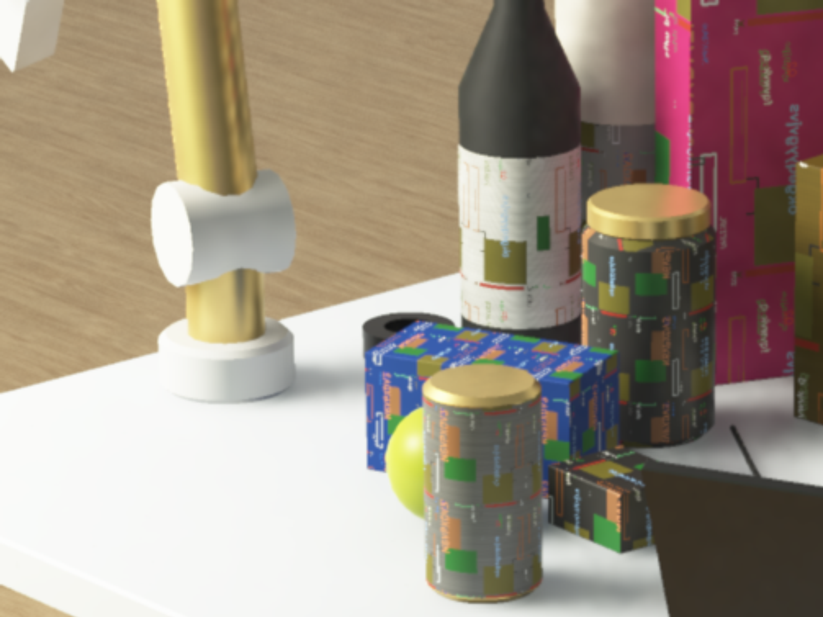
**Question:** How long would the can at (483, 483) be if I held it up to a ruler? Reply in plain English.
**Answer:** Along its longest axis, the can at (483, 483) measures 0.13 m.

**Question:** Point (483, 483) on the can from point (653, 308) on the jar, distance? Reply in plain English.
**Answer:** A string stretched from point (483, 483) on the can to point (653, 308) on the jar would measure 0.28 m.

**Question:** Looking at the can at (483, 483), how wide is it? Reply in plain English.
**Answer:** The width across the can at (483, 483) works out to 0.06 m.

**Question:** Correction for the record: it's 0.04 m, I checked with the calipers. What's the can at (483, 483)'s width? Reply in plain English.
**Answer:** Edge to edge, the can at (483, 483) spans 0.04 m.

